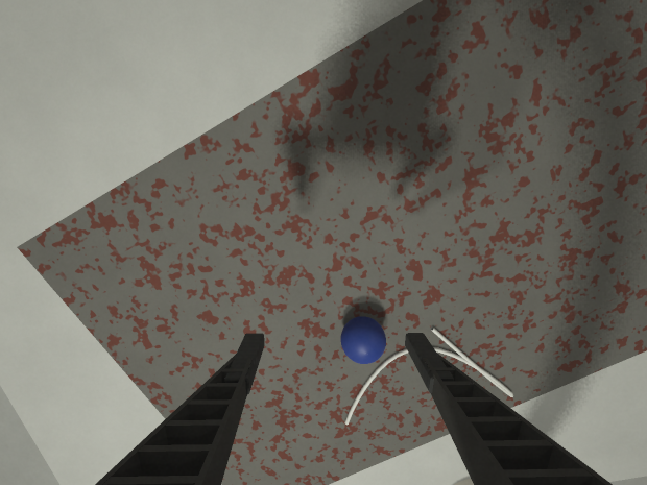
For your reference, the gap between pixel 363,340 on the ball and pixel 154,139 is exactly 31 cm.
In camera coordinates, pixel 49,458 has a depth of 39 cm.
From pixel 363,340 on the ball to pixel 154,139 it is 31 cm.
